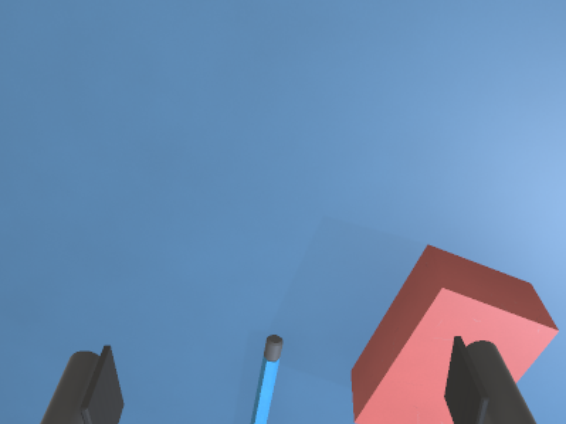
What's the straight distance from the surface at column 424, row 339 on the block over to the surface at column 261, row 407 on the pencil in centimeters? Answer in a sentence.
The direct distance between the surface at column 424, row 339 on the block and the surface at column 261, row 407 on the pencil works out to 9.7 centimetres.
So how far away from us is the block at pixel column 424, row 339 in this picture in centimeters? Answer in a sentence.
The depth of the block at pixel column 424, row 339 is 21.3 centimetres.
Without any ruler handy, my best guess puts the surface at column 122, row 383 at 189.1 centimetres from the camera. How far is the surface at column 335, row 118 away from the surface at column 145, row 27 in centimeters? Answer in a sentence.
The direct distance between the surface at column 335, row 118 and the surface at column 145, row 27 works out to 7.5 centimetres.
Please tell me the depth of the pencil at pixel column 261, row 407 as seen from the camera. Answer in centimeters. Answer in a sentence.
The range from the camera to the pencil at pixel column 261, row 407 is 26.8 centimetres.
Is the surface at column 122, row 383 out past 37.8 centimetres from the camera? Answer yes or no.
no
